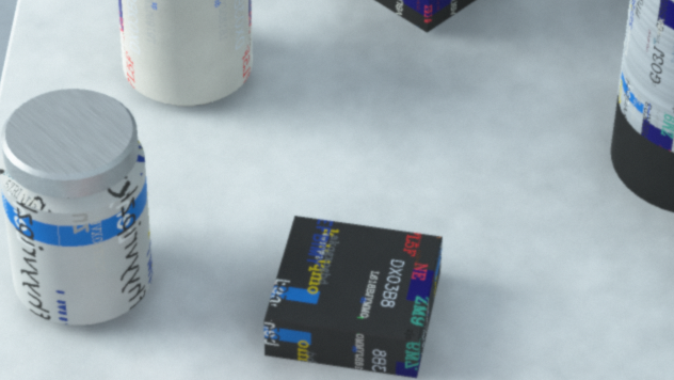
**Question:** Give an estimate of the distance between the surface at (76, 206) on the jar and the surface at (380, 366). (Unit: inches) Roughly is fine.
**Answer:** 6

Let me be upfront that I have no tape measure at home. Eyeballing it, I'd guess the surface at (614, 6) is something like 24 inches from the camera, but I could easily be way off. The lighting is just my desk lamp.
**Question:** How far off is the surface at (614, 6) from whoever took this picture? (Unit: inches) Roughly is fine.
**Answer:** 49

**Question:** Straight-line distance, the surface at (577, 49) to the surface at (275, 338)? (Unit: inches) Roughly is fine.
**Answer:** 11

